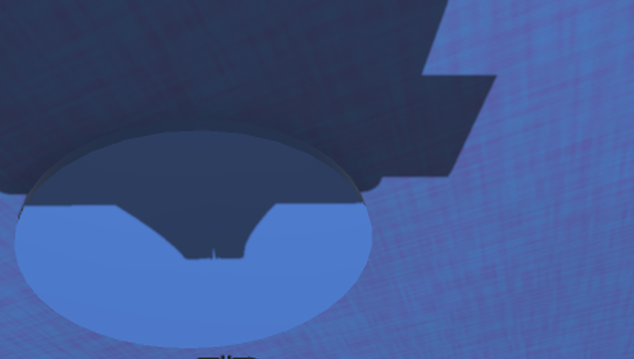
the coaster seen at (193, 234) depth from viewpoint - 0.13 m
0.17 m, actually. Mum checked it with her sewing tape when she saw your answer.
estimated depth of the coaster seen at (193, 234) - 0.17 m
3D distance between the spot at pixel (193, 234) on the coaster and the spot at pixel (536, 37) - 0.11 m
